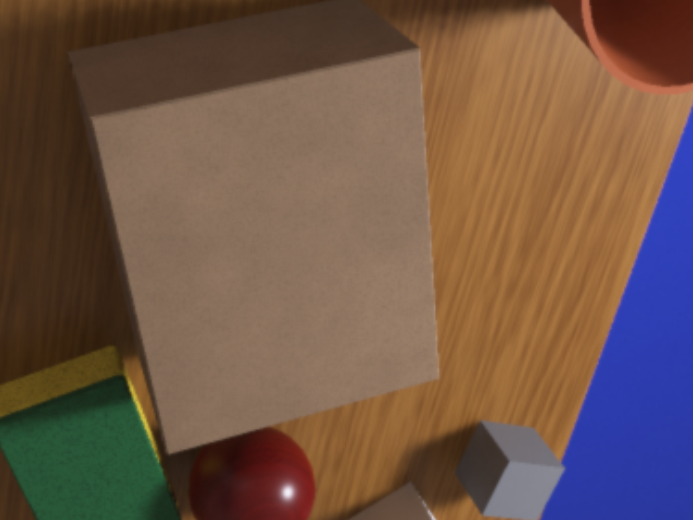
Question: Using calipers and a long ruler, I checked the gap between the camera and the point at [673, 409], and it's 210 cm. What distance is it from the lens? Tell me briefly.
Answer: Based on your figure, 210 cm.

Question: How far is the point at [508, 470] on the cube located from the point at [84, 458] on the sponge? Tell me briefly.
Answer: 24.2 cm

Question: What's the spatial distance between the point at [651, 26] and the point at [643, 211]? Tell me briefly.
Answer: I get 13.8 cm.

